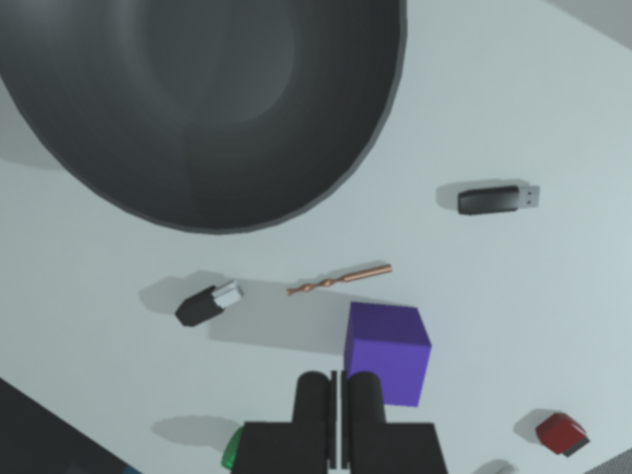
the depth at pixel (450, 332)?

about 0.255 meters

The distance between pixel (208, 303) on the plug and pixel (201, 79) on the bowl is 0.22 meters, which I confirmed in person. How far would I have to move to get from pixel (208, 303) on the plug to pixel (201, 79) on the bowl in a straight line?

0.22 meters

